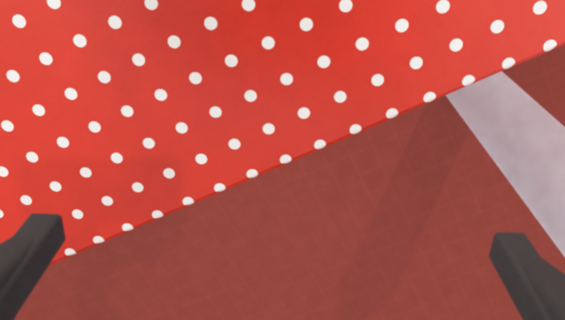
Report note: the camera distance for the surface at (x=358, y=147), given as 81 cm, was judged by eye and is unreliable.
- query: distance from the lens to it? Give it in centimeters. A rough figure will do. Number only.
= 97
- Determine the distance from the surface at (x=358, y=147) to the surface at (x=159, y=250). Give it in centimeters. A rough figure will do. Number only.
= 46
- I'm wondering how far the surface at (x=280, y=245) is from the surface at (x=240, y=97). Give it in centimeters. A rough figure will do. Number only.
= 90
